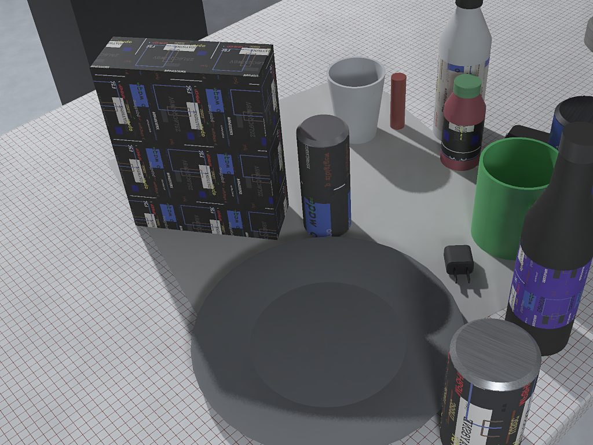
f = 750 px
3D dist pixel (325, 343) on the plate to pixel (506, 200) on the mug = 0.22 metres
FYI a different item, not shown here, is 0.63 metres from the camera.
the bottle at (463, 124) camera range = 0.84 metres
